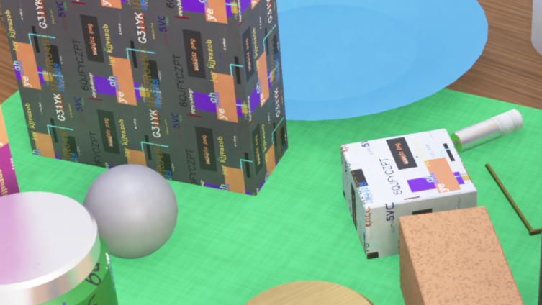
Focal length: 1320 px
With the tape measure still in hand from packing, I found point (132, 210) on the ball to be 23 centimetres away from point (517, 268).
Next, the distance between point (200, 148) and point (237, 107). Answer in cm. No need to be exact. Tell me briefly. 5 centimetres
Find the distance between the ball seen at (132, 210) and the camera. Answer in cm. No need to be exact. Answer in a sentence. The depth is 78 centimetres.
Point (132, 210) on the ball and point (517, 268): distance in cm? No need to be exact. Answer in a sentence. It comes to 23 centimetres.
